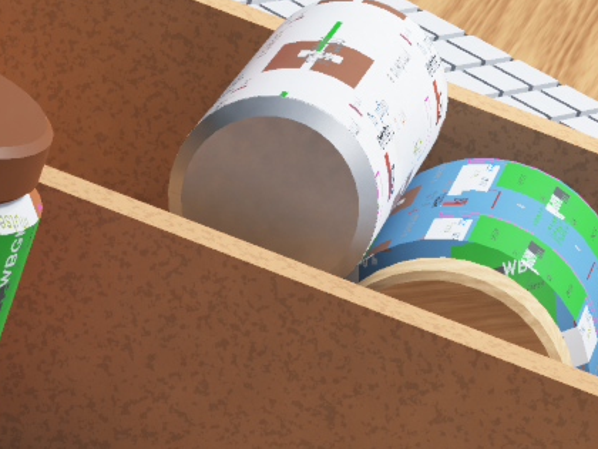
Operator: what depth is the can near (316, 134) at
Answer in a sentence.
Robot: It's about 1.3m away.
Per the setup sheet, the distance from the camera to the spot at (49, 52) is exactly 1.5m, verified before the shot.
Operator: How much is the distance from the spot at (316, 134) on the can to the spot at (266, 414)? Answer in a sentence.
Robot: It comes to 0.07m.
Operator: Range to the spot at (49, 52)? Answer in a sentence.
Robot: It's 1.5m.
